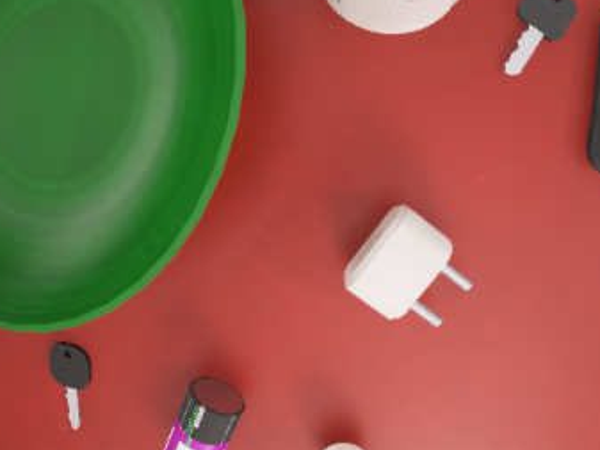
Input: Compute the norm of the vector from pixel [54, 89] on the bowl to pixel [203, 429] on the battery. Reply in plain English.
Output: It's about 15.8 centimeters.
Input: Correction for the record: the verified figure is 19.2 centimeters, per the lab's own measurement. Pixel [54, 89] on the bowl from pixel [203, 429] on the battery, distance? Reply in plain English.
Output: Straight line: 19.2 centimeters.
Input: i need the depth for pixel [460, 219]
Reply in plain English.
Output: 23.4 centimeters.
